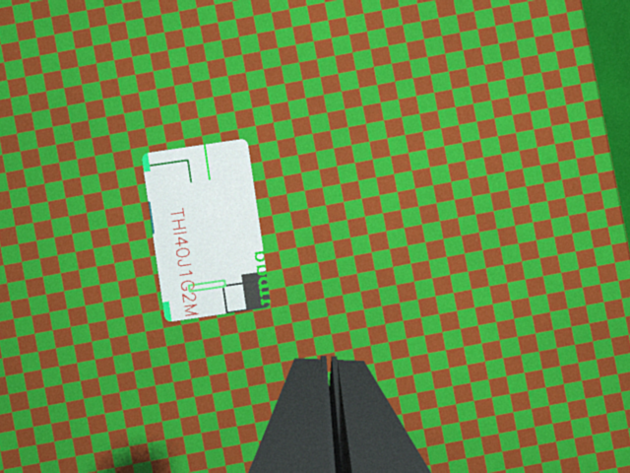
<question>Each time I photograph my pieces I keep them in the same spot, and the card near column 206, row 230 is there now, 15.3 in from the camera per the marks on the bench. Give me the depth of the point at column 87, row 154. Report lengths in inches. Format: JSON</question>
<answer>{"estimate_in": 15.2}</answer>
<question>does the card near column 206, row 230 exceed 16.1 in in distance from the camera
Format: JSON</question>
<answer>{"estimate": false}</answer>
